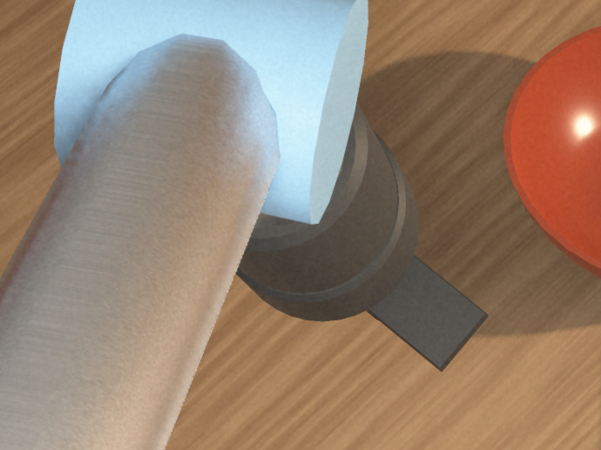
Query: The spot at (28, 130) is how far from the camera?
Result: Roughly 101.8 centimetres
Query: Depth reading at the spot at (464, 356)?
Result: Roughly 95 centimetres
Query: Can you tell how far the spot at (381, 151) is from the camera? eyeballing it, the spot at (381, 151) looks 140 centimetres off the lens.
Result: Roughly 69.8 centimetres
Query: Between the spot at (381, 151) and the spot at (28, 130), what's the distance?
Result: Roughly 35 centimetres
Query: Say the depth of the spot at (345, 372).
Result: Roughly 94.4 centimetres
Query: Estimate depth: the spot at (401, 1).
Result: Roughly 106.9 centimetres
